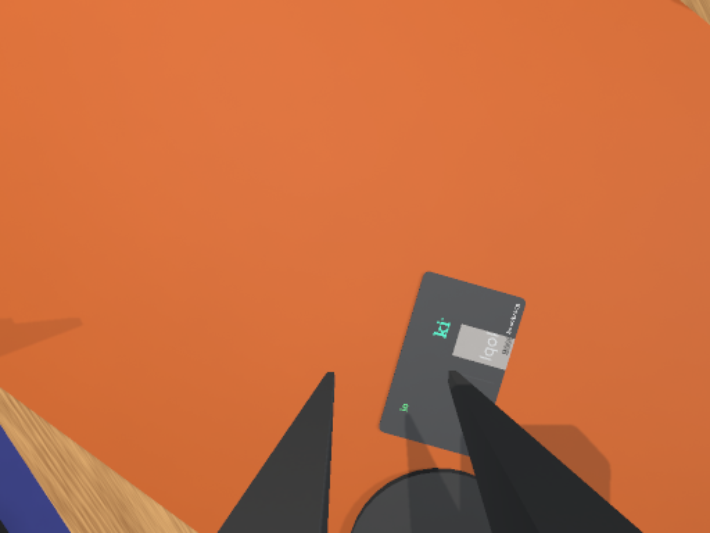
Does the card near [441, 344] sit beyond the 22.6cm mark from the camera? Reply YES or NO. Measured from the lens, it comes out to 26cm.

YES

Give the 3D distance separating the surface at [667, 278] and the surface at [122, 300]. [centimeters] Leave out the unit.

34.9

